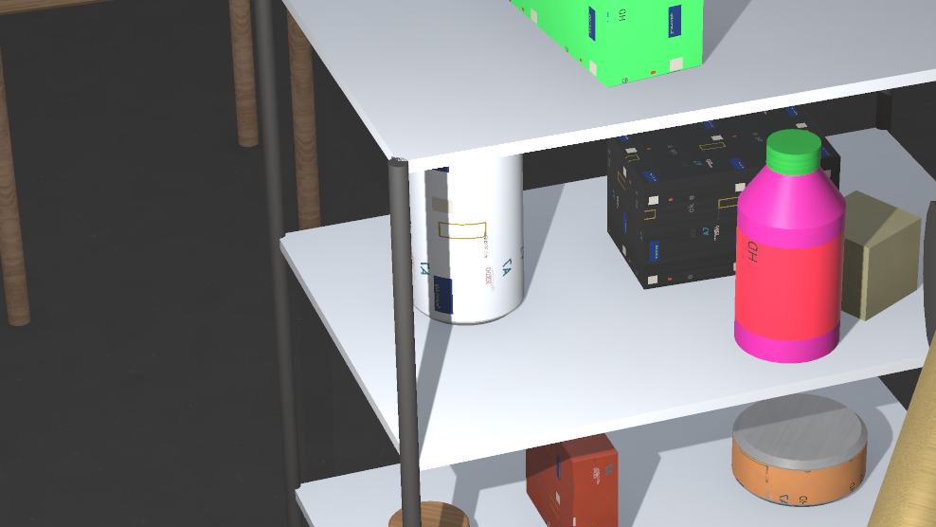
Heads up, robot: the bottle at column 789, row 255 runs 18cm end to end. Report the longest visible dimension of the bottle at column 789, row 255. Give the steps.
Real size = 18.0 cm (given)
Answer: 18.0 cm
